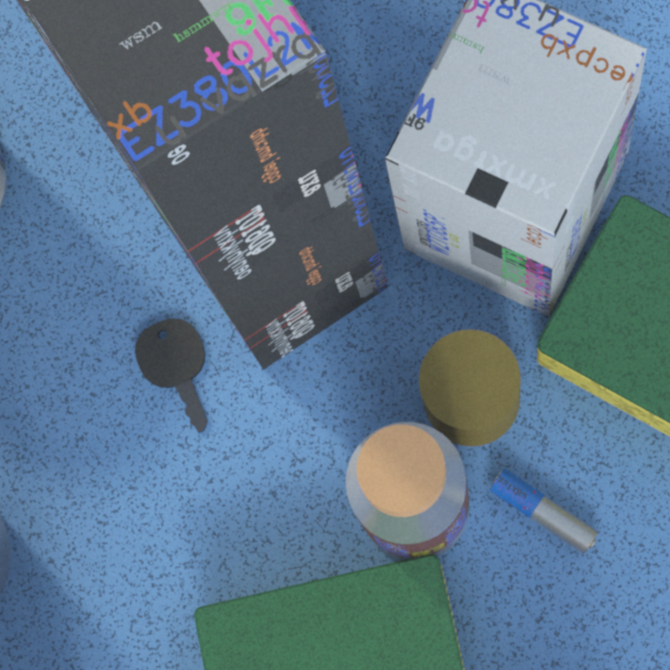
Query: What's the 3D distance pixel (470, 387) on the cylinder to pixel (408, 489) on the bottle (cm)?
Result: 8 cm
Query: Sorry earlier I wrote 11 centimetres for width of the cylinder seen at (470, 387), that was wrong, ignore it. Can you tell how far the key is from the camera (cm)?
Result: 80.3 cm
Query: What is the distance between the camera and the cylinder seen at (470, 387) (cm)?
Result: 76.3 cm
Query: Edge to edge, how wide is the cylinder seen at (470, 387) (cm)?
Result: 3.7 cm
